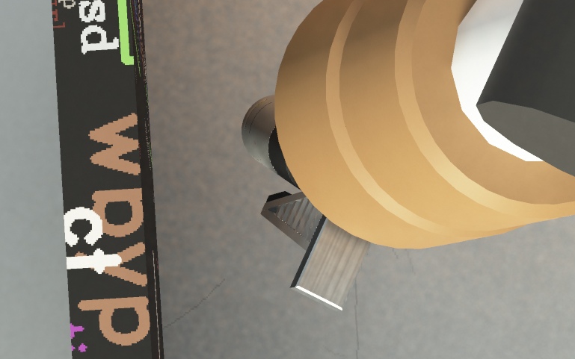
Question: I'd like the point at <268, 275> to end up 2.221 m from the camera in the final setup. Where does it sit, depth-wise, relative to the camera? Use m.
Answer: 1.157m

